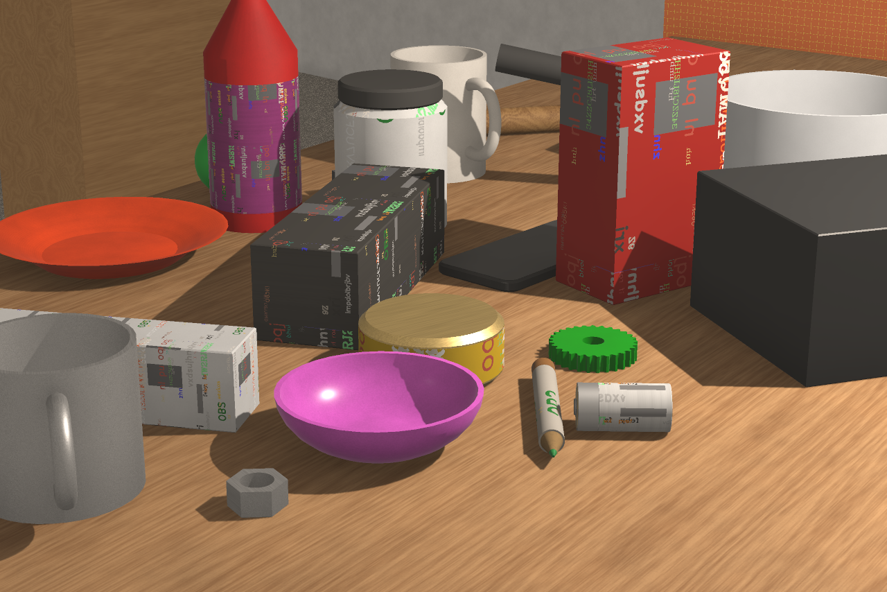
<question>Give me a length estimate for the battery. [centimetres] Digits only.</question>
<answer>5.2</answer>
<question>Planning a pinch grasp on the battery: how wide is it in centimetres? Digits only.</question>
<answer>2.5</answer>
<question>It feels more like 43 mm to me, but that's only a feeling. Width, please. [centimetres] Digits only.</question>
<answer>2.5</answer>
